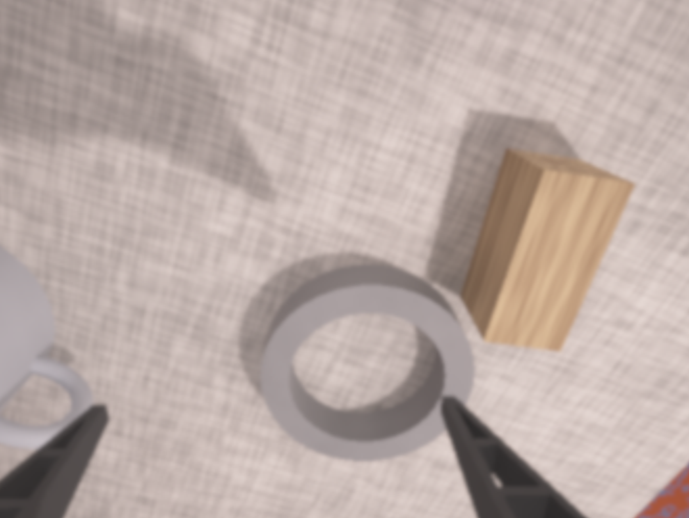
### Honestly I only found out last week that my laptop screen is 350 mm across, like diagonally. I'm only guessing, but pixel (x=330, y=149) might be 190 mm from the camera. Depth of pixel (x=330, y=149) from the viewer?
approximately 225 mm

